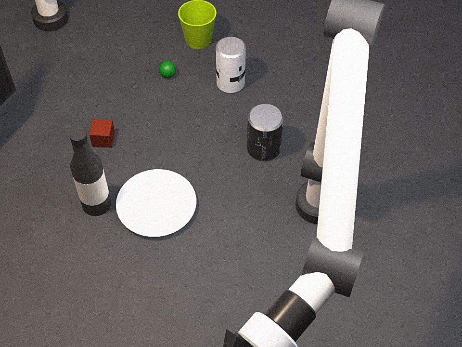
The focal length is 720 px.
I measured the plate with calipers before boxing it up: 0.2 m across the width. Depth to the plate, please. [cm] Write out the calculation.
True size = 20.0 cm (as stated)
Edges: (116, 202), (196, 202)
Apparent size = 196 - 116 = 80 px
Distance from the camera = focal length · true size / apparent size = 720 · 20.0 / 80 = 180.0 cm
